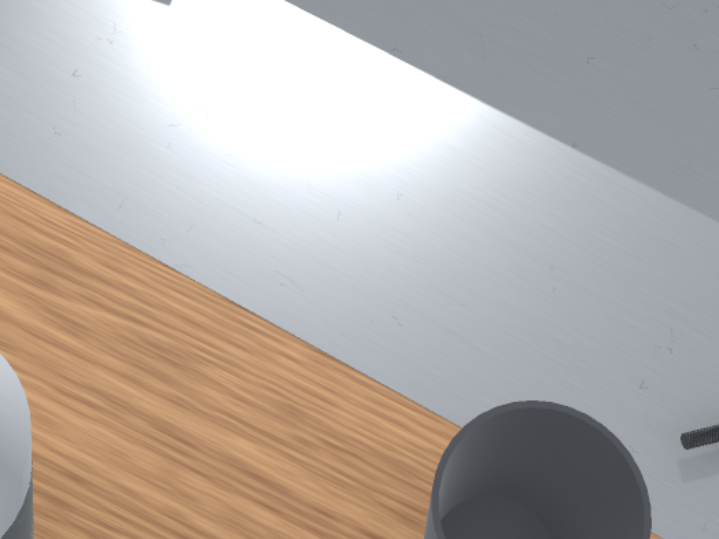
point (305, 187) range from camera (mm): 793
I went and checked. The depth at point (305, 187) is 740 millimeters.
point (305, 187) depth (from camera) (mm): 740
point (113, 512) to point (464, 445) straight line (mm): 144
